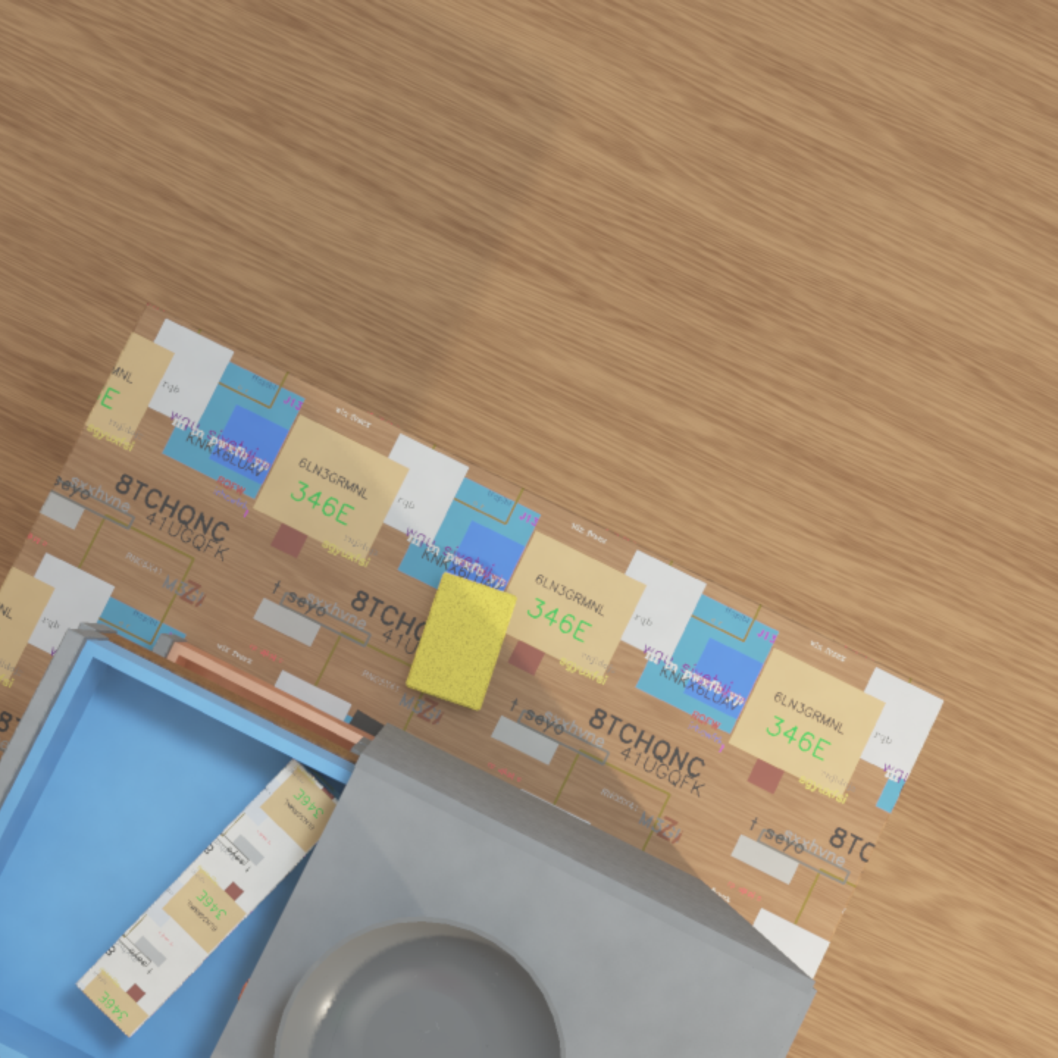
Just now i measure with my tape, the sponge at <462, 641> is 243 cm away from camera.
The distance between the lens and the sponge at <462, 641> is 243 cm.
